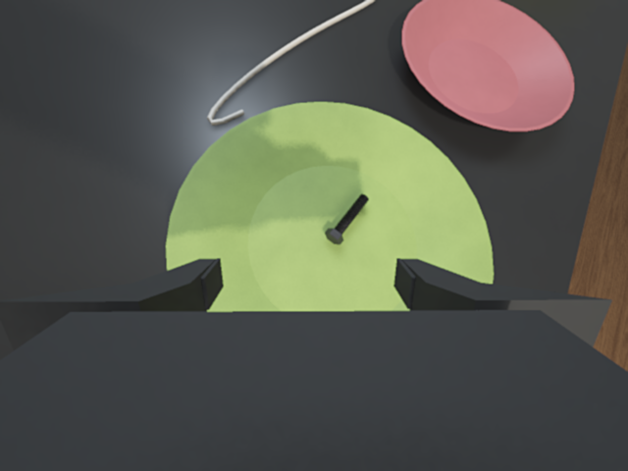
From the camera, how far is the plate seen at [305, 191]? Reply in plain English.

Relative to the camera, the plate seen at [305, 191] sits at a depth of 20.5 cm.

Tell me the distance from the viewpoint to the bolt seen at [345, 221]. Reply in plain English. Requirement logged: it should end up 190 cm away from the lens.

The camera sees the bolt seen at [345, 221] at a depth of 19.1 cm.

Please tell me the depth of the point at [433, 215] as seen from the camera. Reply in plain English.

Along the camera's viewing axis, the point at [433, 215] is 20.6 cm out.

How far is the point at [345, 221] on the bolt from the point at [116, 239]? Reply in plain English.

The segment joining the point at [345, 221] on the bolt and the point at [116, 239] has a length of 15.9 cm.

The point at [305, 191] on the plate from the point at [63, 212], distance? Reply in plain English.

The distance from the point at [305, 191] on the plate to the point at [63, 212] is 16.8 cm.

